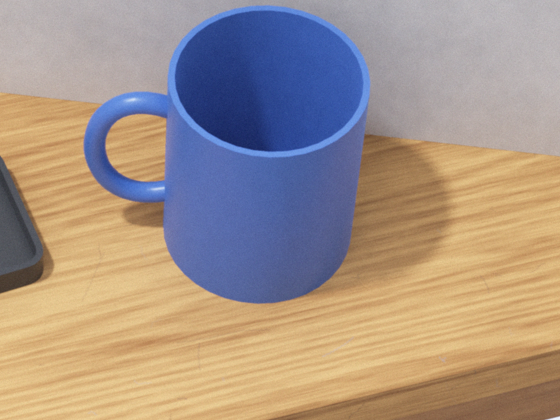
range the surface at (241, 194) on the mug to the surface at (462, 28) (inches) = 5.5
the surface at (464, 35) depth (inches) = 43.2
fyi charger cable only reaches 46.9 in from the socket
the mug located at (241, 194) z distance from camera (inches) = 40.6
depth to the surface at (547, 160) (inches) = 45.4
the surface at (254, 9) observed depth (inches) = 41.8
